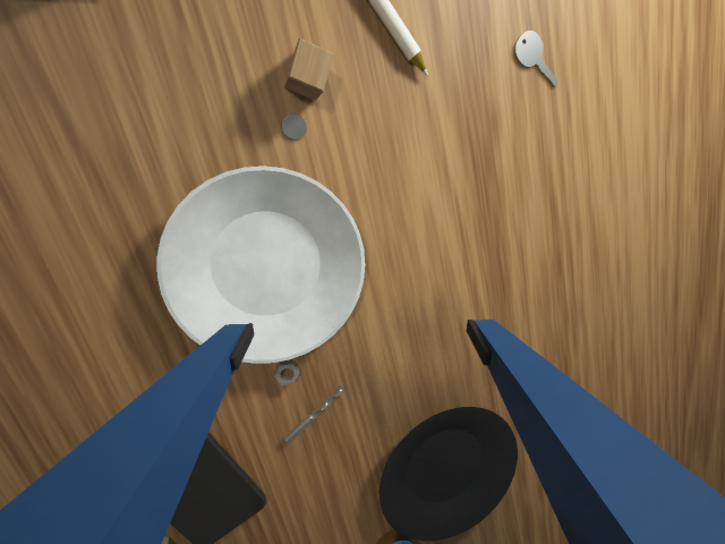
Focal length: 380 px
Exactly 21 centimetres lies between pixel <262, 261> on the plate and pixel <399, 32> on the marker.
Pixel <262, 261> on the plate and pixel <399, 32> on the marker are 21 centimetres apart.
